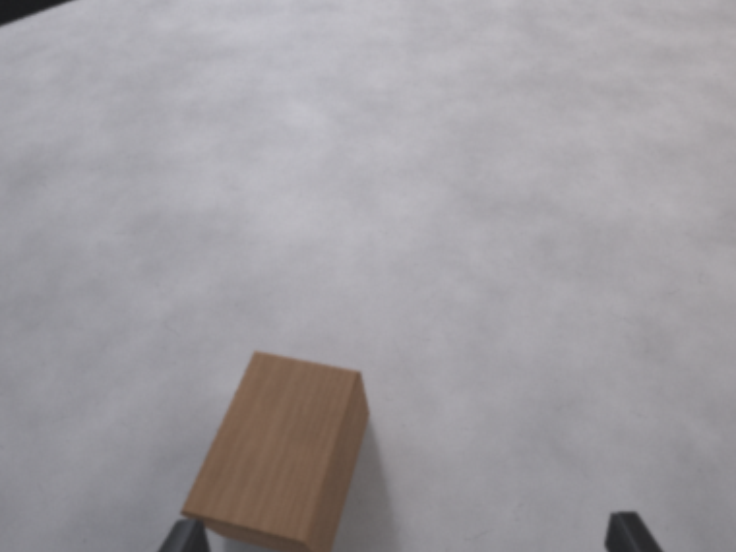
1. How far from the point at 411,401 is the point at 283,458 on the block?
9 centimeters
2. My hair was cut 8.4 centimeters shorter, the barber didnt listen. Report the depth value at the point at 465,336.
29.1 centimeters
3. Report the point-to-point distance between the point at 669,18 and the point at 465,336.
46.7 centimeters
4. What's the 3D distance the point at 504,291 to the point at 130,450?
23.8 centimeters
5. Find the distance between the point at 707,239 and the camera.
32.2 centimeters
